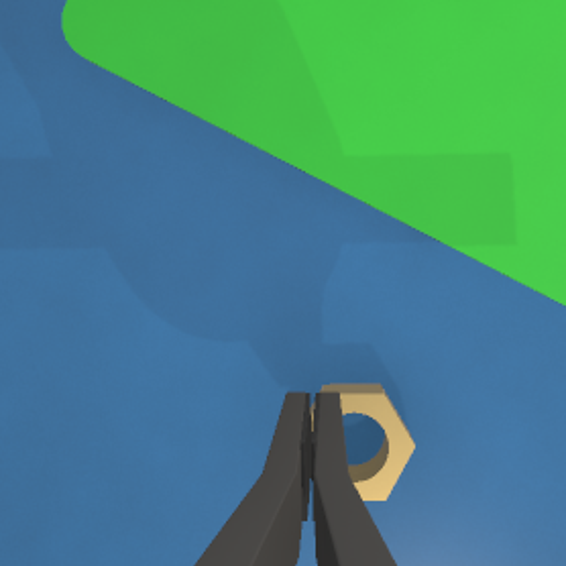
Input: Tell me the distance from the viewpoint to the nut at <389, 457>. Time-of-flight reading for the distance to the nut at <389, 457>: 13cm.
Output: 13cm
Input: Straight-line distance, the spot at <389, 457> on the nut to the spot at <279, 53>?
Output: 8.3cm
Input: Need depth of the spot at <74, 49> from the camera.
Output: 14.1cm
